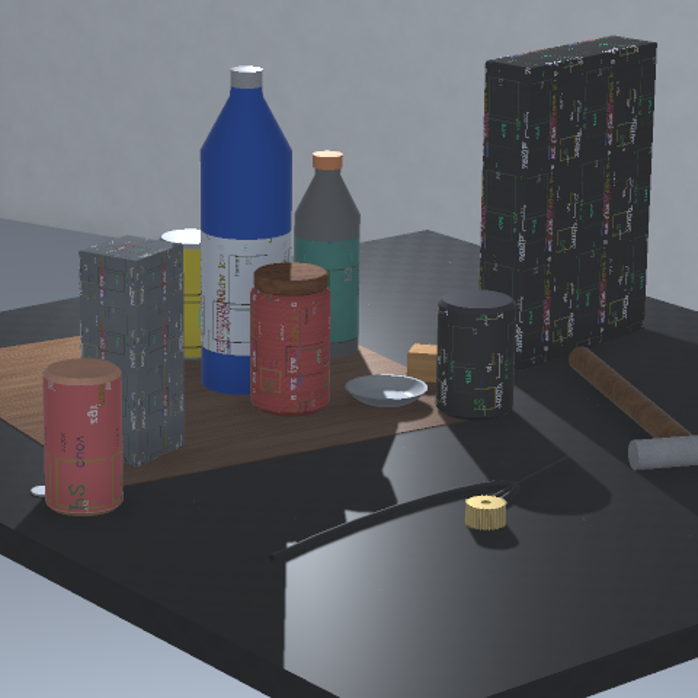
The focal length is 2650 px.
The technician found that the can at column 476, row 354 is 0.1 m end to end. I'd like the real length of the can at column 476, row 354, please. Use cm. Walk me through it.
Physical size = 10.0 cm (given)
So the length is 10.0 cm.
